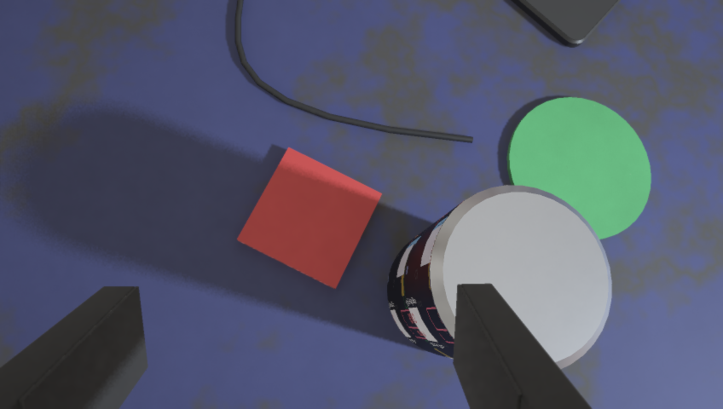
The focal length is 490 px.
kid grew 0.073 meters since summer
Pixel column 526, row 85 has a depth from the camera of 0.332 meters.
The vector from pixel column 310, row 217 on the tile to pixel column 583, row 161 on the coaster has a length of 0.181 meters.
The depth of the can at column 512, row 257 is 0.189 meters.
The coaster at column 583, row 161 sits 0.32 meters from the camera.
